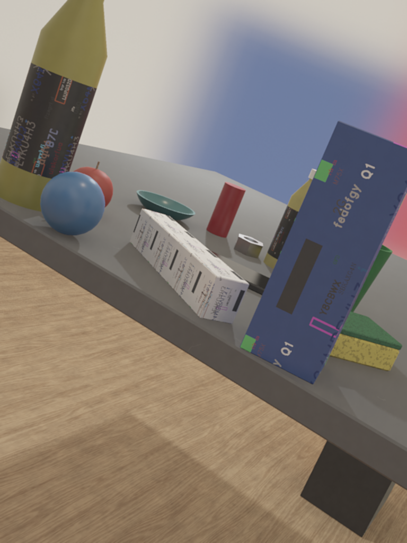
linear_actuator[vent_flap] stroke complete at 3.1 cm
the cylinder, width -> 3.4 cm
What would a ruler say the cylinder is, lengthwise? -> 8.2 cm
